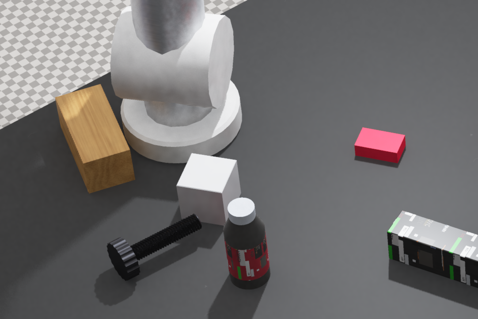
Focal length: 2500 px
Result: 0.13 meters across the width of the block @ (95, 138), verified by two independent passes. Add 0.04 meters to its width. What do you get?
0.17 meters
